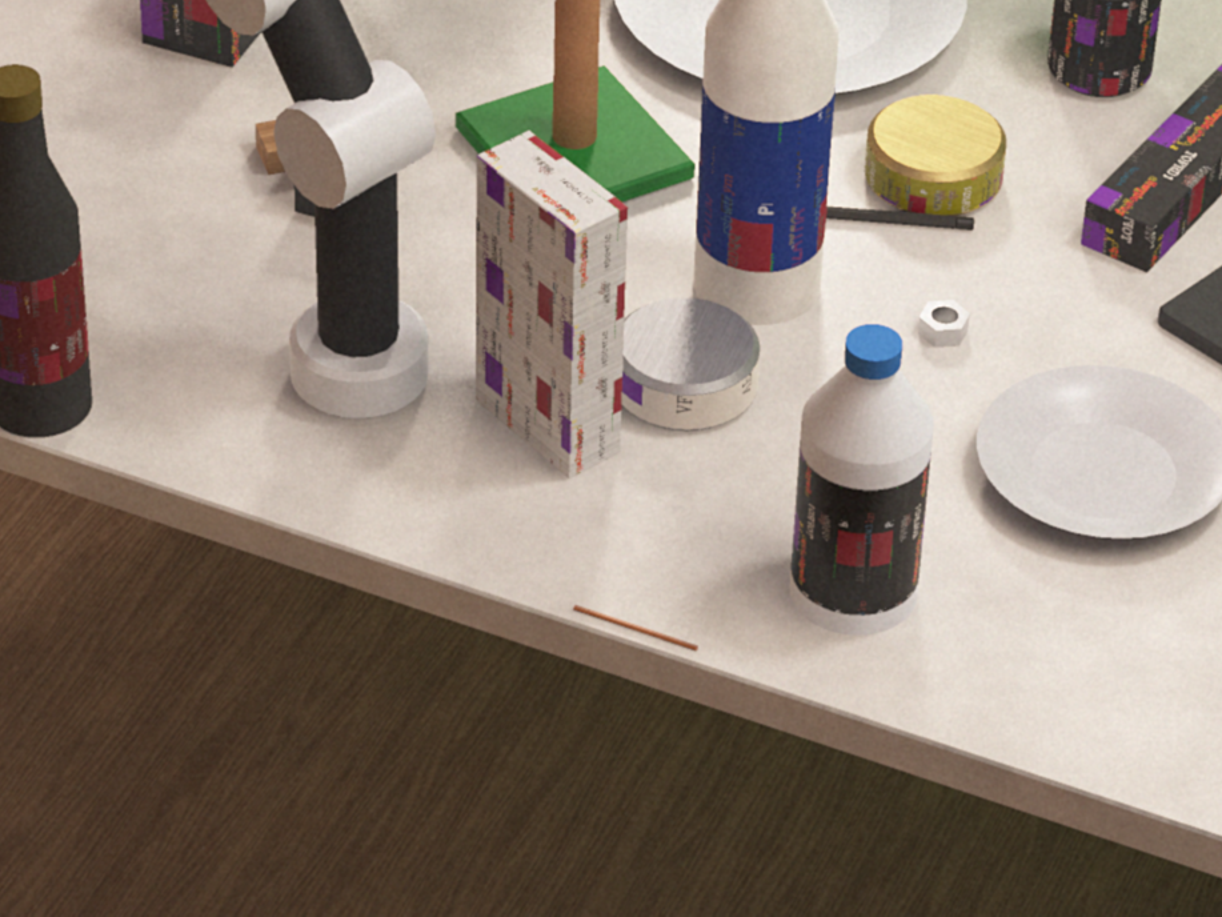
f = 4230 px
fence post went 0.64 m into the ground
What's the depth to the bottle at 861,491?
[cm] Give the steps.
True size ≈ 7.0 cm
Edges: (797, 474), (928, 484)
Size in pixels = √((928 - 797)² + (484 - 474)²) = 131 px
Depth = focal length · true size / size in pixels = 4230 · 7.0 / 131 = 226.0 cm
